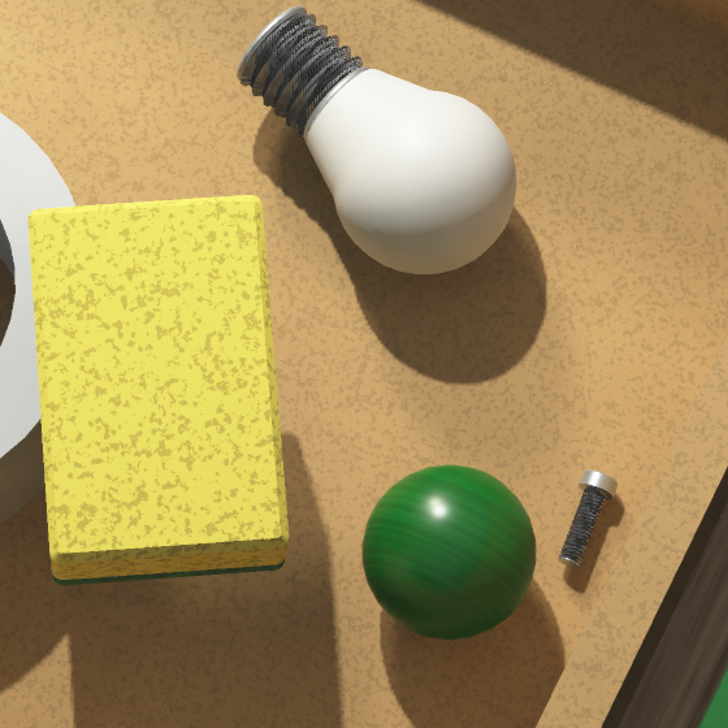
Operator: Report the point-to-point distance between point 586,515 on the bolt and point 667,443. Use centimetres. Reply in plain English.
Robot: I'd say 3 cm.
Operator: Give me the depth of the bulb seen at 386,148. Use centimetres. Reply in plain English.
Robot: About 101.2 cm from the camera.
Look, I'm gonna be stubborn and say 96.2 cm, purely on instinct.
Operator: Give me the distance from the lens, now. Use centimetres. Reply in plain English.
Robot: 101.2 cm.
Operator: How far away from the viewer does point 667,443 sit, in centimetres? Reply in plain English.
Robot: Point 667,443 sits about 103.5 cm away.
